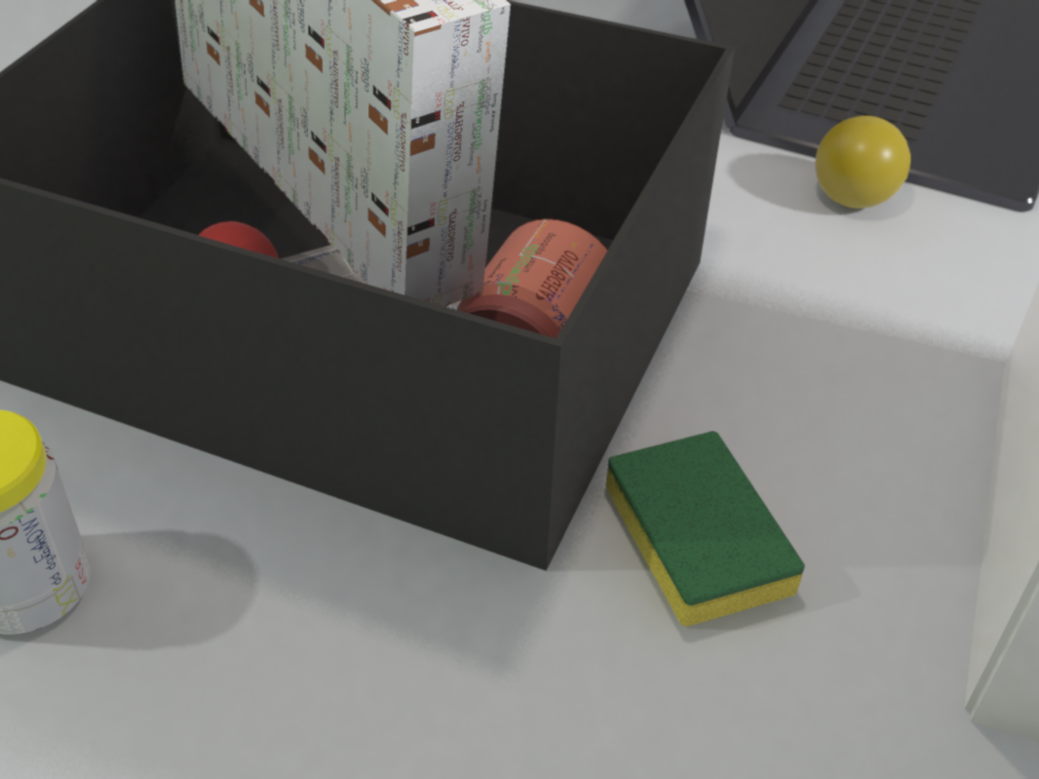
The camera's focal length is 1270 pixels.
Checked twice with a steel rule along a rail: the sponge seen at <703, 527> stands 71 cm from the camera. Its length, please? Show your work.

Distance = 71.0 cm (from the question)
Edge pixels: (660, 444), (749, 607)
Span in pixels = √((749 − 660)² + (607 − 444)²) = 186 px
Actual span = distance × span in pixels ÷ focal length = 71.0 × 186 ÷ 1270 = 10.4 cm
